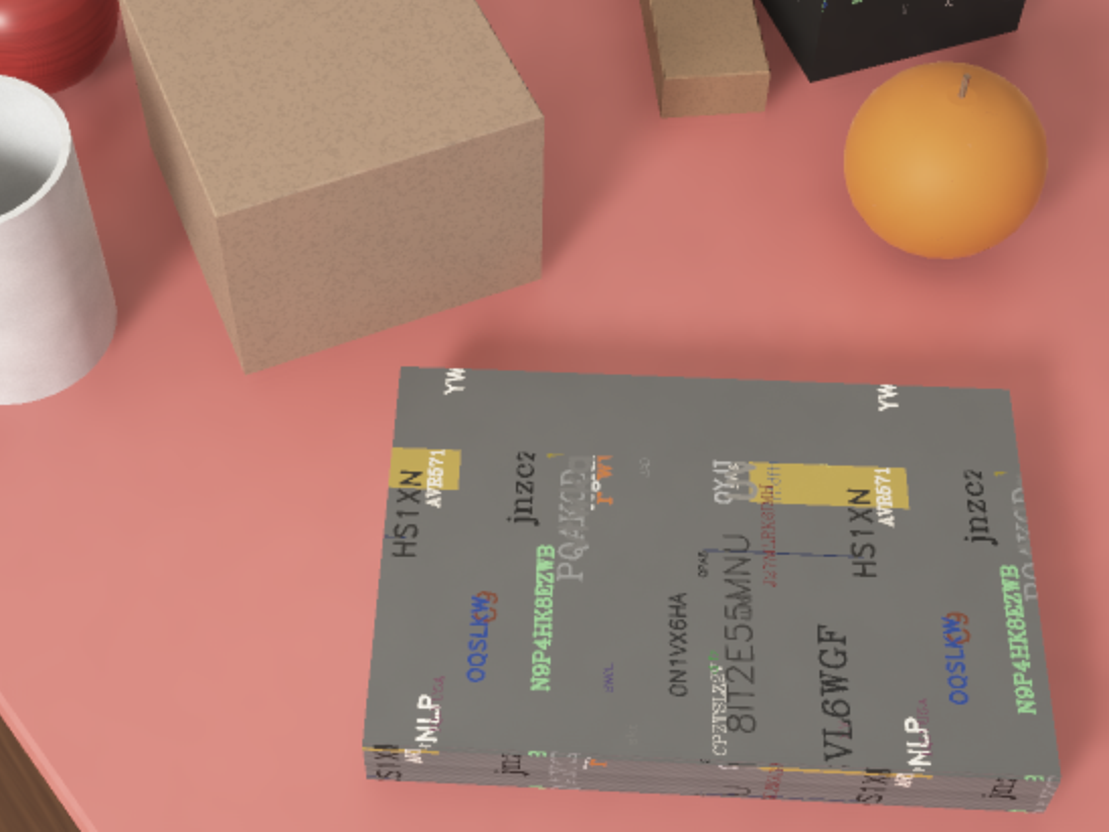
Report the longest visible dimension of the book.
21.5cm.
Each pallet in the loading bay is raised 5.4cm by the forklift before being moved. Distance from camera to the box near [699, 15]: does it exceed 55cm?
Yes.
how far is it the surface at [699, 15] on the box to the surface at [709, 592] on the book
27.4cm.
